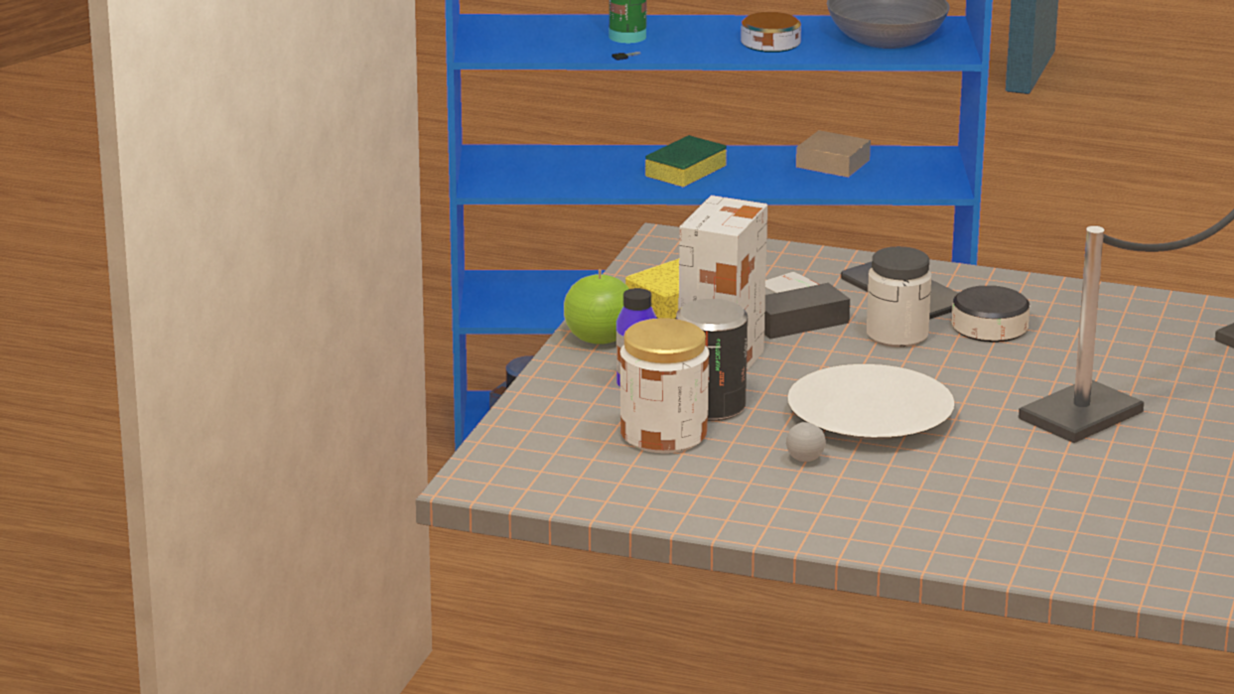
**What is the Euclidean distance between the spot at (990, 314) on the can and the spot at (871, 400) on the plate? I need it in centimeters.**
~21 centimetres.

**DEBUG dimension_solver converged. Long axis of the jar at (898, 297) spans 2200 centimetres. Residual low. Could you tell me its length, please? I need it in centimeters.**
2200 centimetres can't be right. It looks like about 11 centimetres.

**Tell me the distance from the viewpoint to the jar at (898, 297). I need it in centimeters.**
~329 centimetres.

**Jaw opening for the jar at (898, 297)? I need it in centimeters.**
~7 centimetres.

